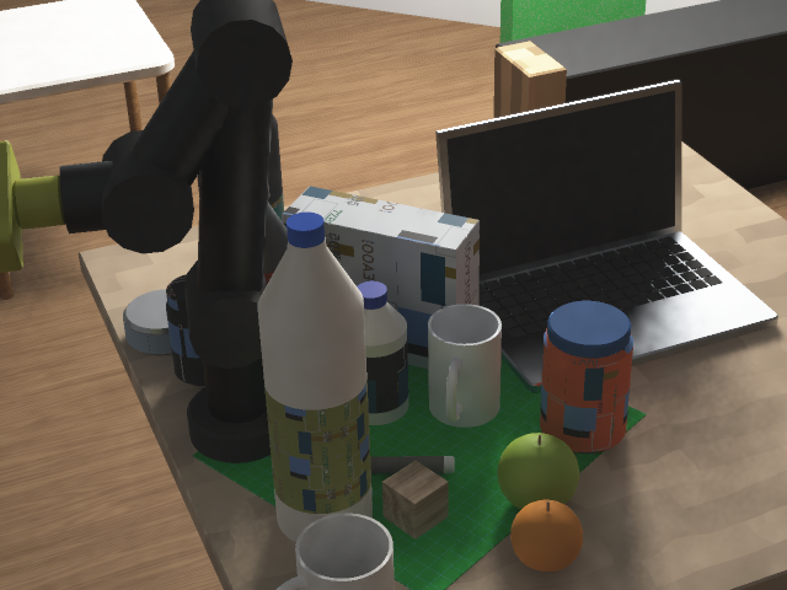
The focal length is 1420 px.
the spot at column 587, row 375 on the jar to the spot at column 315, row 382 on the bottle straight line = 28 cm
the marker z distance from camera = 134 cm
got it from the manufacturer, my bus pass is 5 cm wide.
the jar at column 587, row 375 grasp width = 8 cm
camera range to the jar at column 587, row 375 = 131 cm
